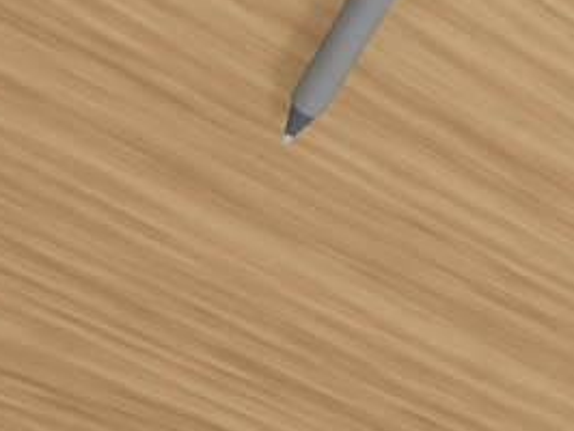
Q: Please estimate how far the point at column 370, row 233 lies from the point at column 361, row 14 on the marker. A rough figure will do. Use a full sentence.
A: The 3D distance between the point at column 361, row 14 on the marker and the point at column 370, row 233 comes to 0.12 m.
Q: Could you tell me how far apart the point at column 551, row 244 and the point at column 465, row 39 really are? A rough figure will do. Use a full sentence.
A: Between the point at column 551, row 244 and the point at column 465, row 39, the distance is 0.11 m.
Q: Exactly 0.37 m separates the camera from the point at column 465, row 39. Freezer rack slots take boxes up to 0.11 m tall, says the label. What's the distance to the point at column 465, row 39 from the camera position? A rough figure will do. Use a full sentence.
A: Measured from the camera, the point at column 465, row 39 is 0.37 m away.
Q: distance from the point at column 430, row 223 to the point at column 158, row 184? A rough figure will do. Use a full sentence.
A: Going straight from the point at column 430, row 223 to the point at column 158, row 184 covers 0.12 m.
